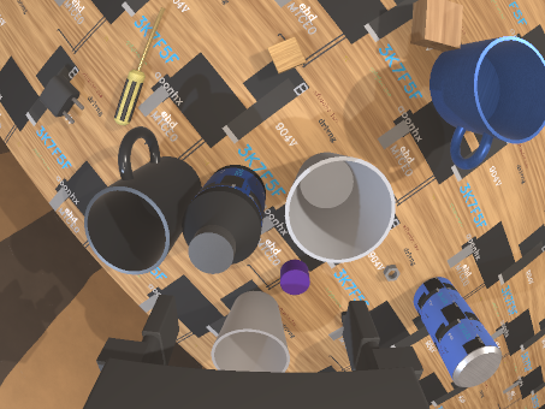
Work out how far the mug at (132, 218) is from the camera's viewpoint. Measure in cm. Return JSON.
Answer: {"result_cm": 31.4}
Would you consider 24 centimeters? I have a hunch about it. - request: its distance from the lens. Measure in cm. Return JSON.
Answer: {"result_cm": 31.4}
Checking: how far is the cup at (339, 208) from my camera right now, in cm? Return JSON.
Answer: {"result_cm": 33.2}
